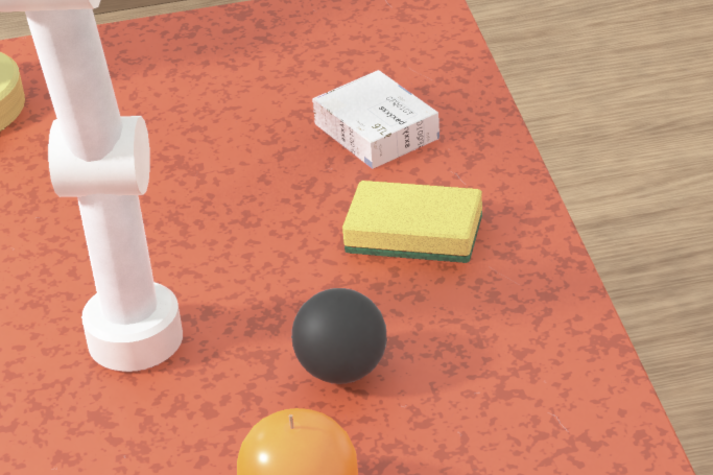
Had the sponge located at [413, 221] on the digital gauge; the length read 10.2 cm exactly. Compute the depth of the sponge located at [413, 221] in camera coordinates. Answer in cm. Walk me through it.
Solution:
Actual size = 10.2 cm (as stated)
Edges: (347, 215), (479, 226)
Apparent size = sqrt((479 - 347)^2 + (226 - 215)^2) = 132 px
Focal length ≈ 1760 px
Distance = focal length * actual size / apparent size = 1760 * 10.2 / 132 = 136.0 cm
